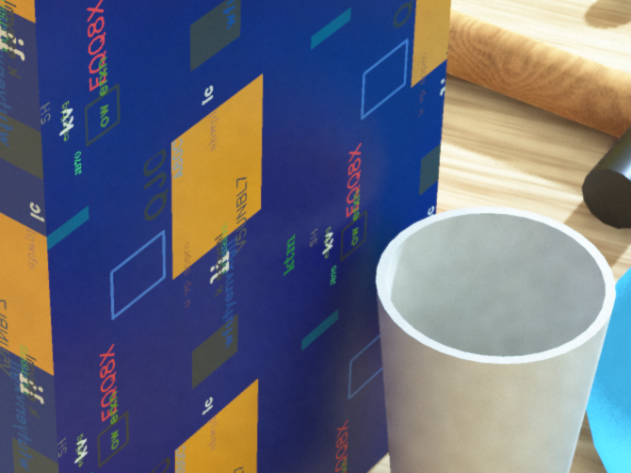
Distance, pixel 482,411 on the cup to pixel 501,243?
They're about 0.068 m apart.

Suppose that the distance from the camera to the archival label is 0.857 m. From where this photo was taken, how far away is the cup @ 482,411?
About 0.805 m.

